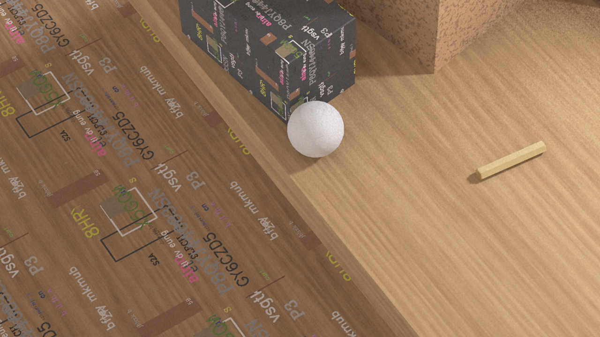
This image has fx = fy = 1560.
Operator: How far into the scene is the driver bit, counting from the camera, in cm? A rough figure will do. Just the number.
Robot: 109
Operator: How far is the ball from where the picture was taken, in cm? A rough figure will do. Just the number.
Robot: 107
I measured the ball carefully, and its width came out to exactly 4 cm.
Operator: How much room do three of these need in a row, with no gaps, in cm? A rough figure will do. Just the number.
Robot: 12
